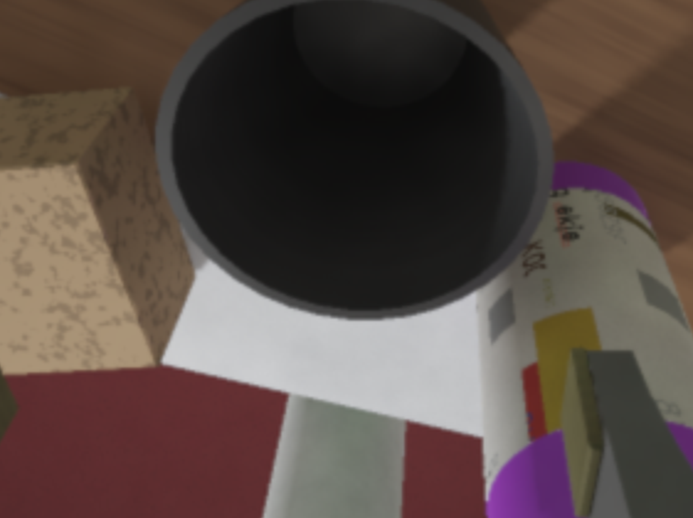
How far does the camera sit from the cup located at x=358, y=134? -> About 21.4 cm.
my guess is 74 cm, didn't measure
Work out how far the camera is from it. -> It's about 21.4 cm away.
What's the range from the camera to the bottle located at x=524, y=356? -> About 18.2 cm from the camera.
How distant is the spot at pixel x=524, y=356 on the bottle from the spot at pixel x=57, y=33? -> roughly 15.8 cm
